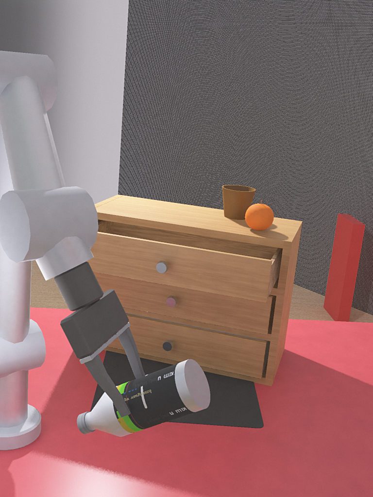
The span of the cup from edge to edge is 71mm.
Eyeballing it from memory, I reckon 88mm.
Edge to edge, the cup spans 71mm.
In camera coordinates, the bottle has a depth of 824mm.
